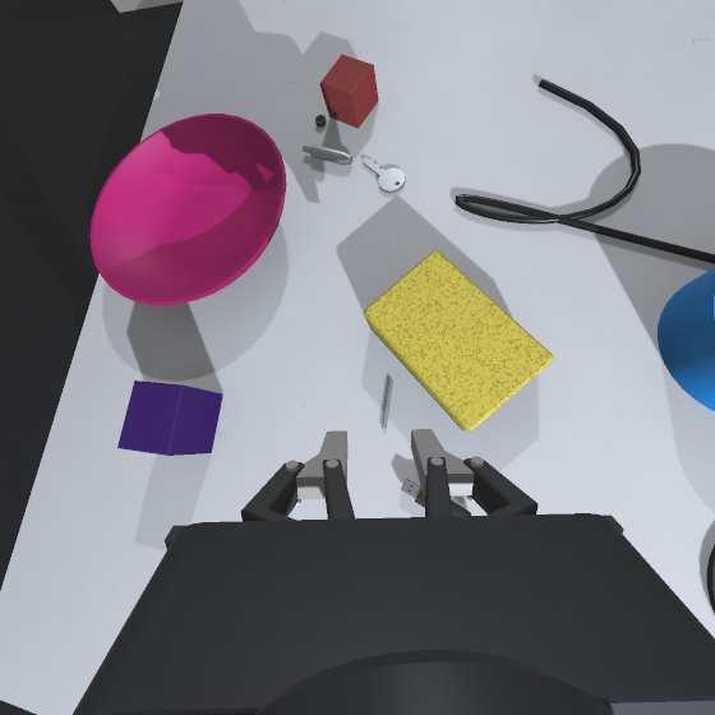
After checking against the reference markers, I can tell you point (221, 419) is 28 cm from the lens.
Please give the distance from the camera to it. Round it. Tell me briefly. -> Point (221, 419) is at a depth of 28 cm.
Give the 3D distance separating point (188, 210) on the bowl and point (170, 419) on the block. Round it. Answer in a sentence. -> The straight-line distance between point (188, 210) on the bowl and point (170, 419) on the block is 22 cm.
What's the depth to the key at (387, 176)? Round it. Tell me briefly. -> The key at (387, 176) is at a depth of 30 cm.
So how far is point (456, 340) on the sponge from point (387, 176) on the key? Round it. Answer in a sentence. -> As the crow flies, point (456, 340) on the sponge to point (387, 176) on the key is 17 cm.
